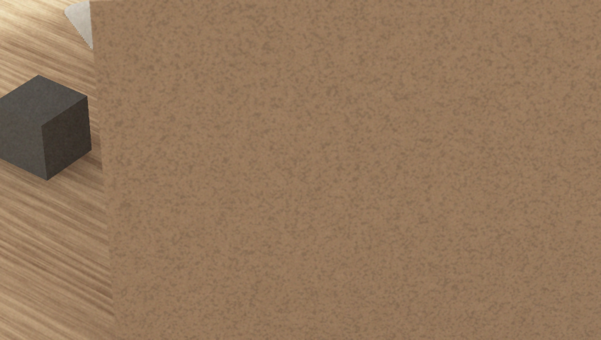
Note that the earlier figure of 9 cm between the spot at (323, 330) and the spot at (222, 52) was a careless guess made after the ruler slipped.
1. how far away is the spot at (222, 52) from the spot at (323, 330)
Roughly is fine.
Approximately 12 cm.
